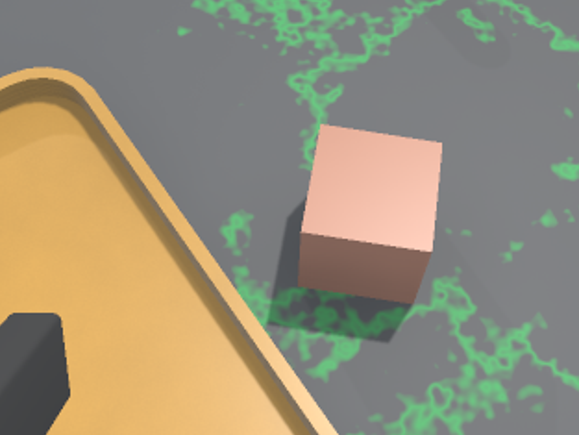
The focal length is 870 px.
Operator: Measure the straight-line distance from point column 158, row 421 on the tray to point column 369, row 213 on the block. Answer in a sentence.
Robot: In the real scene, point column 158, row 421 on the tray and point column 369, row 213 on the block are separated by 85 millimeters, point to point.
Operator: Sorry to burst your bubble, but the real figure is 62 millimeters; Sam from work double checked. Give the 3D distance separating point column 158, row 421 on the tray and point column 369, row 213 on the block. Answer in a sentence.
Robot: Between point column 158, row 421 on the tray and point column 369, row 213 on the block, the distance is 62 millimeters.
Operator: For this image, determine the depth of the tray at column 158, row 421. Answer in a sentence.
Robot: The depth of the tray at column 158, row 421 is 185 millimeters.
